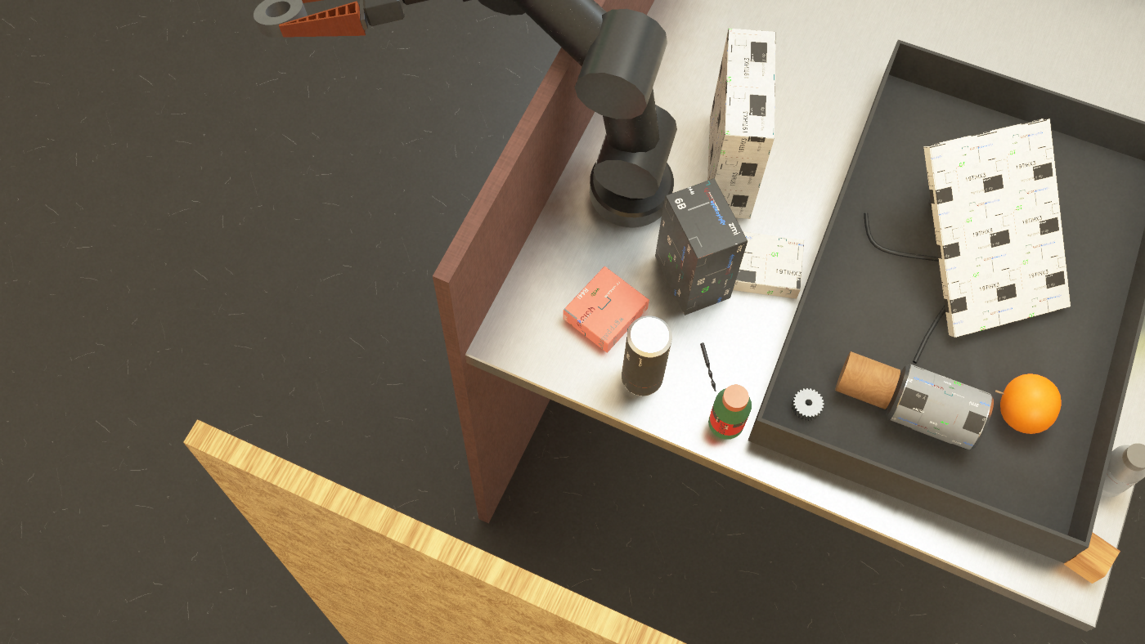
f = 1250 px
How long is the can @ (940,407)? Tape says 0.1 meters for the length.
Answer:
0.1 meters
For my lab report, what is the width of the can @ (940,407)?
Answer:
0.06 meters
